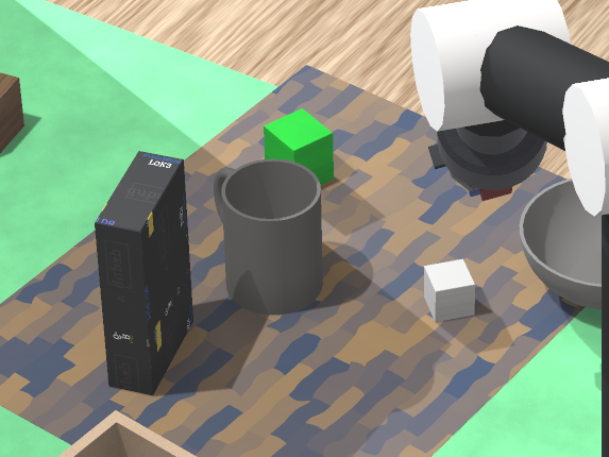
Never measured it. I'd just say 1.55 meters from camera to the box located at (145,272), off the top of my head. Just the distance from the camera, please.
Around 2.07 meters
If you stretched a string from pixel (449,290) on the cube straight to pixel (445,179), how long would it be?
Around 0.19 meters
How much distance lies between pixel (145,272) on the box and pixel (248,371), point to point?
Around 0.15 meters
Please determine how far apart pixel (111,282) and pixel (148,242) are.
Around 0.05 meters
